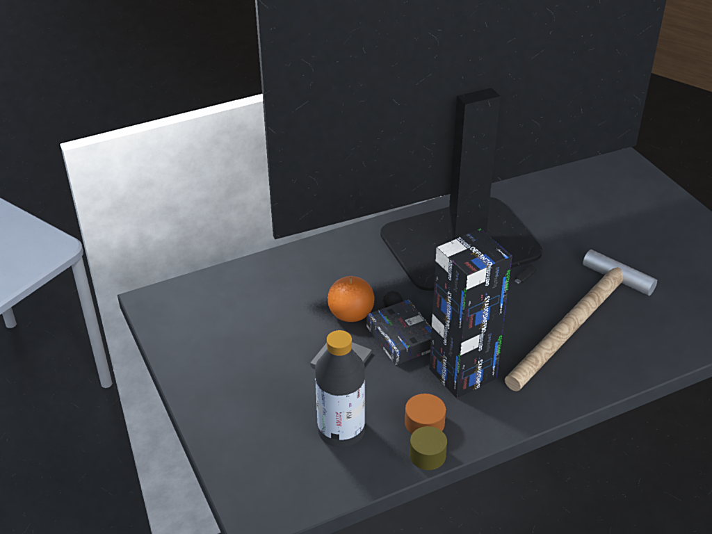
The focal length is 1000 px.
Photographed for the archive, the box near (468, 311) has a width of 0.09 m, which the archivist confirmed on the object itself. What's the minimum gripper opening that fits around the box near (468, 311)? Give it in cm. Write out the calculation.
Actual span = 9.0 cm (your figure)
Answer: 9.0 cm
